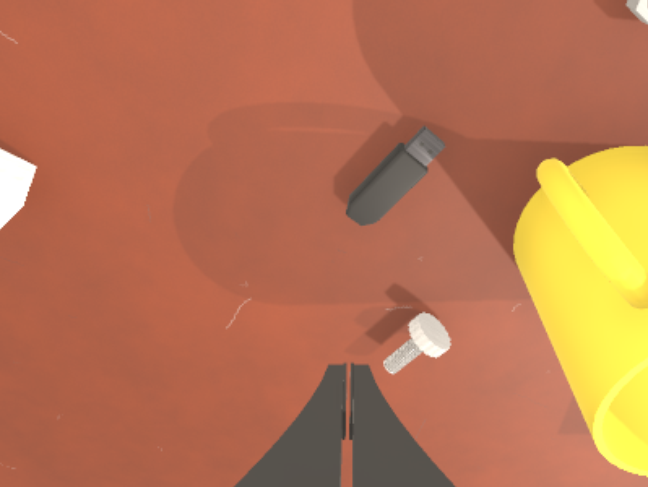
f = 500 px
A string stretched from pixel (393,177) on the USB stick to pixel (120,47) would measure 117 millimetres.
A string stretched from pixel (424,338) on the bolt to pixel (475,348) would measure 50 millimetres.
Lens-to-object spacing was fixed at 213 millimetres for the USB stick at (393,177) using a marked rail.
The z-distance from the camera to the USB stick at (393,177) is 213 millimetres.
